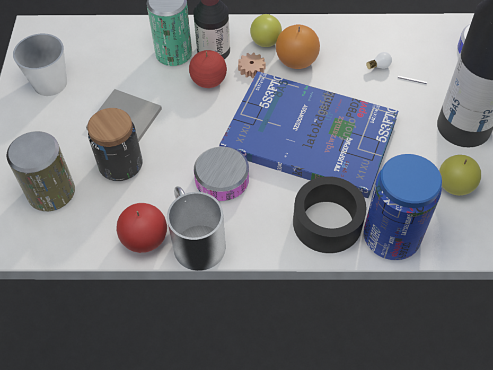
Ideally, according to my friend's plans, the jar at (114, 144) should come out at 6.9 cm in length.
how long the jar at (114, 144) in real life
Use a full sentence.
The longest visible dimension of the jar at (114, 144) is 11.4 cm.

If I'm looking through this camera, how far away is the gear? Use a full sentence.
The z-distance from the camera to the gear is 117.3 cm.

